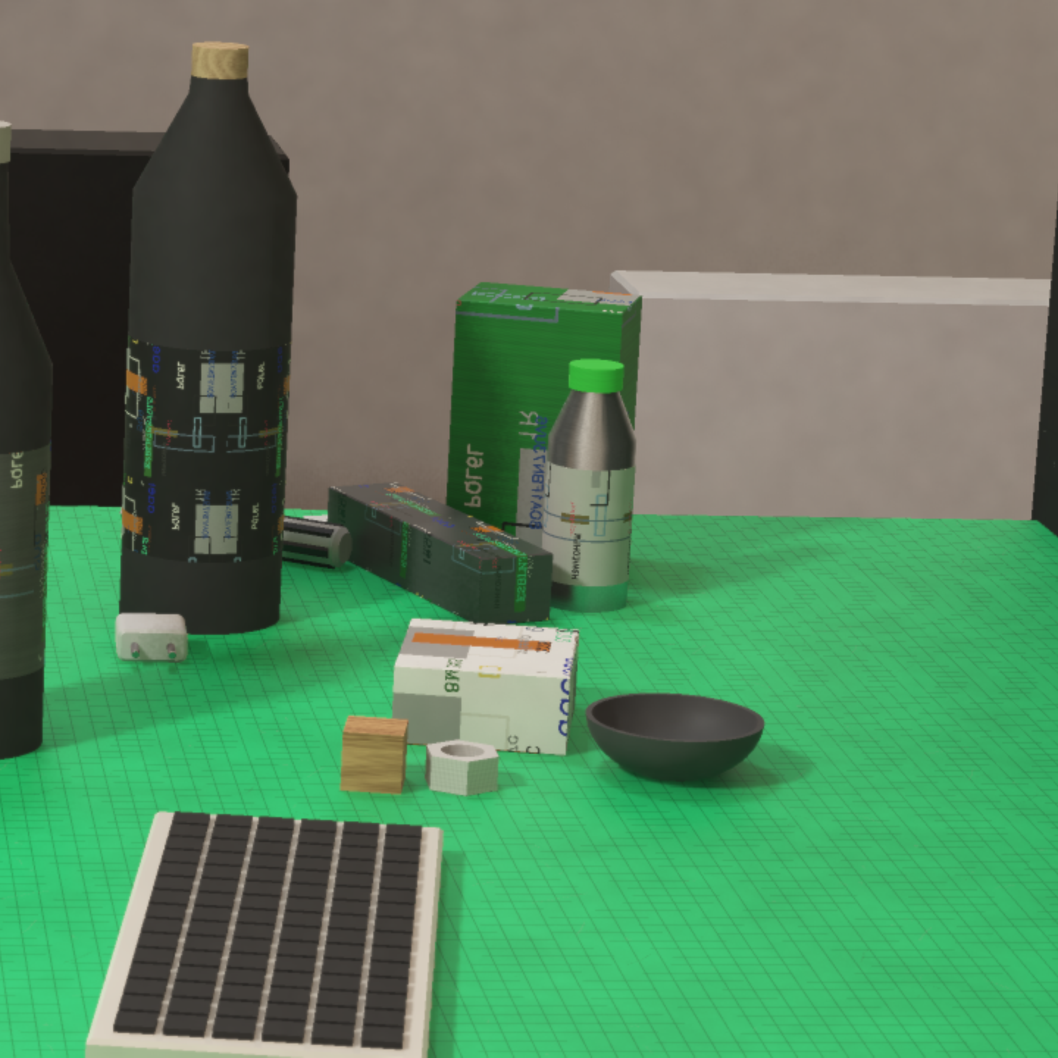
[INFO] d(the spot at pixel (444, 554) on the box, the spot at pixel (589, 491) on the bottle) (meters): 0.09
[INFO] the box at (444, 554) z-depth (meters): 2.34
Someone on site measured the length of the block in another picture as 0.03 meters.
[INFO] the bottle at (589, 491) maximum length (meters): 0.14
